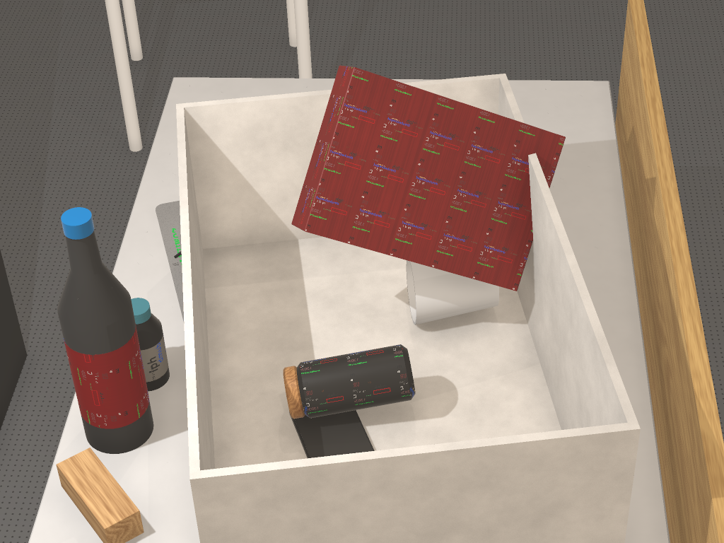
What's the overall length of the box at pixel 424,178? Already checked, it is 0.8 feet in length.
The true length of the box at pixel 424,178, not its pixel size, is 0.8 feet.
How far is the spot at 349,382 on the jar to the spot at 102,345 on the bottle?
In the real scene, the spot at 349,382 on the jar and the spot at 102,345 on the bottle are separated by 0.8 feet, point to point.
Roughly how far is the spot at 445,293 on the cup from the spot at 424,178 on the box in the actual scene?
As the crow flies, the spot at 445,293 on the cup to the spot at 424,178 on the box is 0.5 feet.
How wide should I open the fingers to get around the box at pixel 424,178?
Measured across, the box at pixel 424,178 comes to 0.6 feet.
